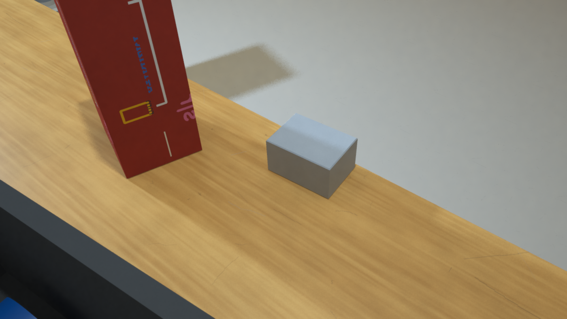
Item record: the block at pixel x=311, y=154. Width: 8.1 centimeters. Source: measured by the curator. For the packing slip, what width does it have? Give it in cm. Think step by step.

Physical span: about 8.1 cm (given)
No estimate is needed, so the answer is 8.1 cm.
